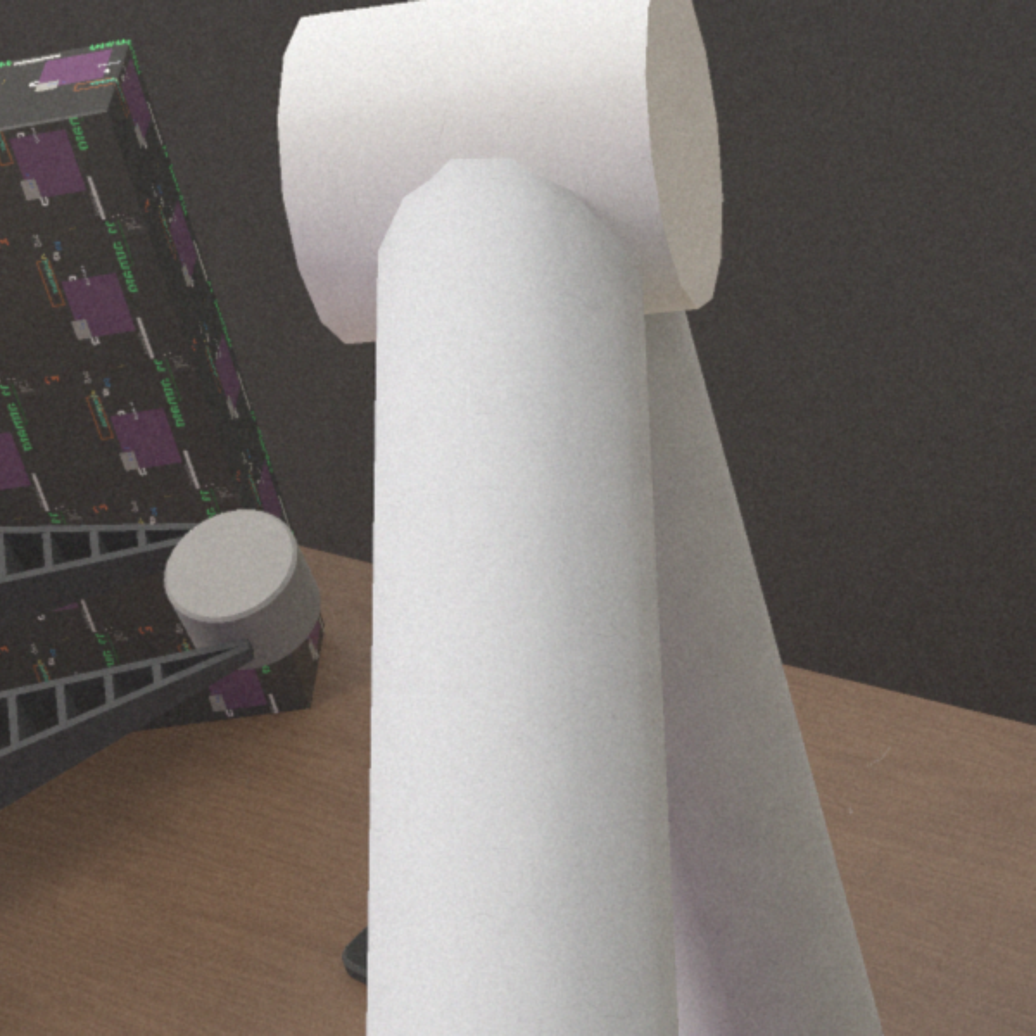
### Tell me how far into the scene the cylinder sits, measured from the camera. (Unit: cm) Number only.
89.8

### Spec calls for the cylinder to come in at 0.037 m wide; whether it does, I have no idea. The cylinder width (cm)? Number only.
3.8

